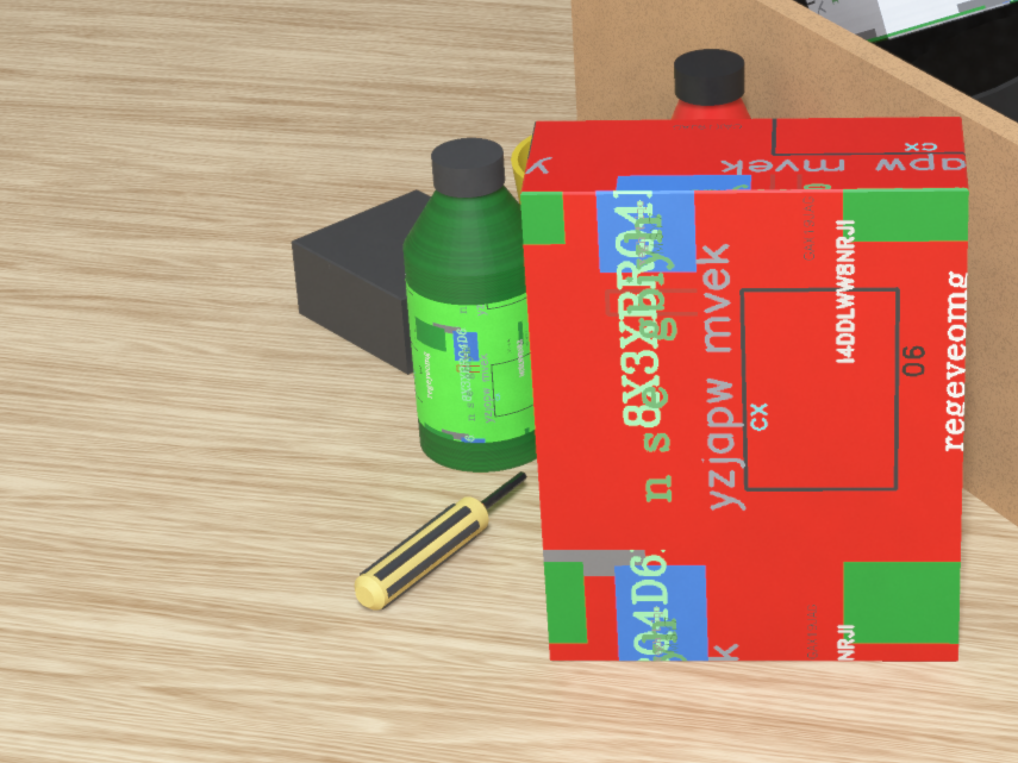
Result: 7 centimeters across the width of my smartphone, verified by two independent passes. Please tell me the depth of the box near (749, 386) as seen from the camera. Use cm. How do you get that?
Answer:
True size ≈ 15.6 cm
Edge pixels: (532, 389), (963, 389)
Size in pixels = 963 - 532 = 431 px
Focal length ≈ 2900 px
Depth = focal length × true size / size in pixels = 2900 × 15.6 / 431 = 105.0 cm
